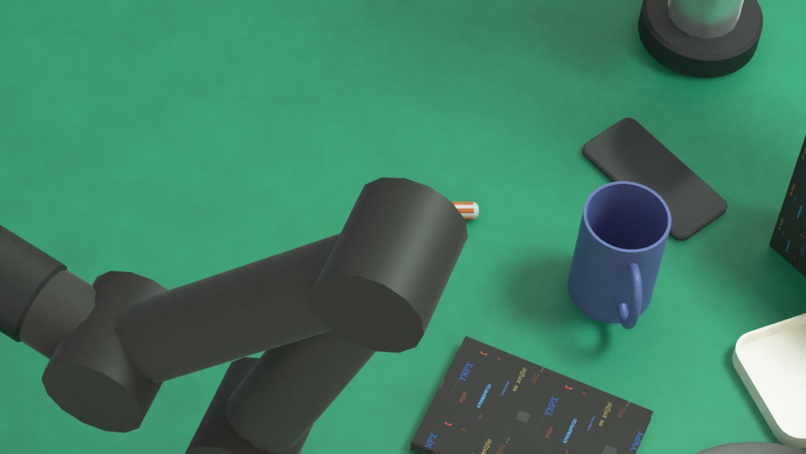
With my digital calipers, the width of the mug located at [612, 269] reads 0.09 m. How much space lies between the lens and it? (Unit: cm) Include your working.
Physical size = 9.0 cm, as given
Edges: (576, 241), (660, 264)
Apparent size = √((660 - 576)² + (264 - 241)²) = 87 px
Focal length ≈ 2360 px
Distance from the camera = focal length × physical size / apparent size = 2360 × 9.0 / 87 = 244.1 cm
